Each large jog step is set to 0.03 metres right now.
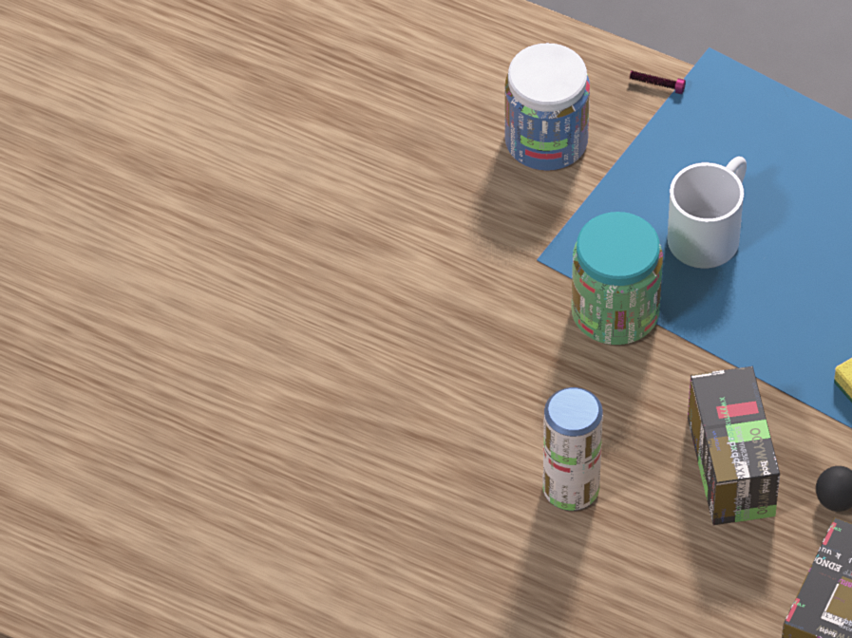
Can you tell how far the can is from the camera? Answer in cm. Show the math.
Actual span ≈ 5.2 cm
Edge pixels: (544, 448), (601, 450)
Span in the image = √((601 - 544)² + (450 - 448)²) = 57 px
Focal length ≈ 3840 px
Distance = focal length · actual span / span in the image = 3840 · 5.2 / 57 = 350.3 cm
